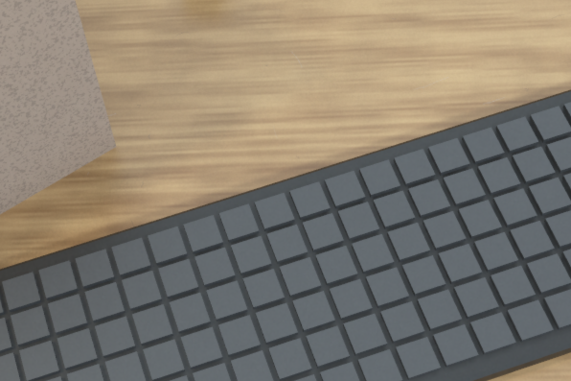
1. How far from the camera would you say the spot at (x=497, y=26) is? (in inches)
Approximately 23.1 inches.
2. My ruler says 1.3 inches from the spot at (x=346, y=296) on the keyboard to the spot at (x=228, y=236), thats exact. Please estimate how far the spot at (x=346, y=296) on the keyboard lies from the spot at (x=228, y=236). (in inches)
1.3 inches.
